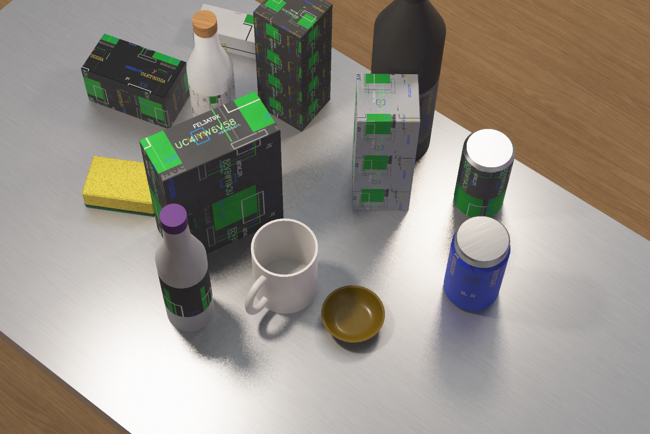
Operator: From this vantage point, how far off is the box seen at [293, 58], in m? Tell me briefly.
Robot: It's about 1.56 metres away.
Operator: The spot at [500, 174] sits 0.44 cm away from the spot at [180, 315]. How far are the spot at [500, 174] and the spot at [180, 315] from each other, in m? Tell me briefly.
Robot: 0.44 cm can't be right. It looks like about 0.44 metres.
